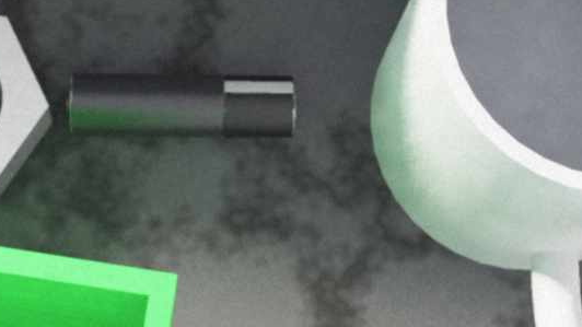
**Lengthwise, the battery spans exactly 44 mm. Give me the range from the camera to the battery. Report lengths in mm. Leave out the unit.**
441

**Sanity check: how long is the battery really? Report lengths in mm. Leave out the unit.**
44

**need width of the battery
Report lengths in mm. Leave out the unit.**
12

